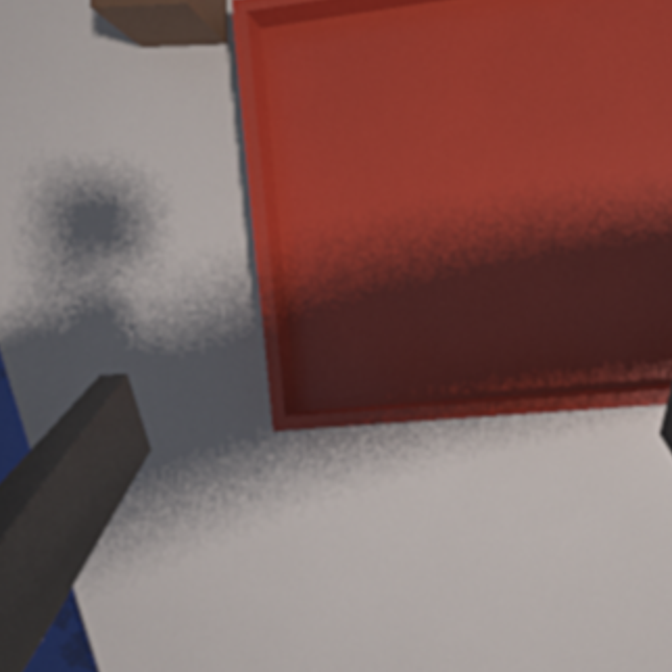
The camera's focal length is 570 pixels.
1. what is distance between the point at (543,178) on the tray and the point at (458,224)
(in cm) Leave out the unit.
4.3
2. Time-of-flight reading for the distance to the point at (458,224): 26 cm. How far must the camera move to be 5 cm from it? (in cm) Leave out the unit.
21
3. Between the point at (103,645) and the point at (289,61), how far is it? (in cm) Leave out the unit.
31.2
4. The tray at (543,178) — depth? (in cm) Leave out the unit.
24.9
